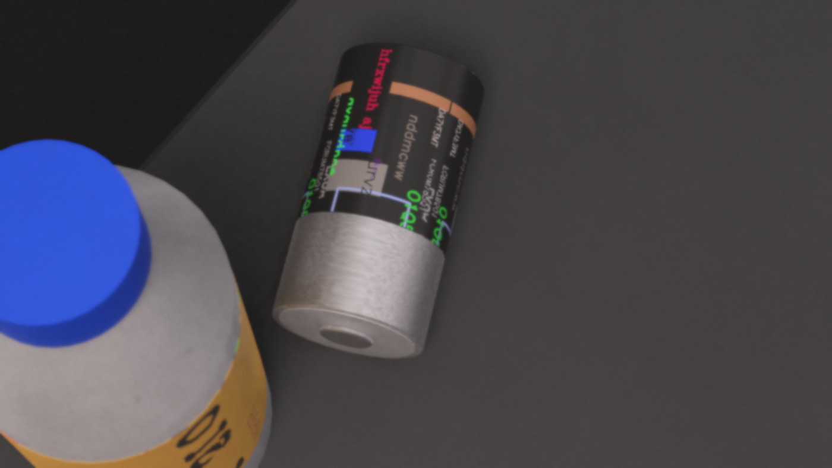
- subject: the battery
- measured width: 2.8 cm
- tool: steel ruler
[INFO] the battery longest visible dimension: 5.8 cm
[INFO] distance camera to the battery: 32.7 cm
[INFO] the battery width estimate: 2.8 cm
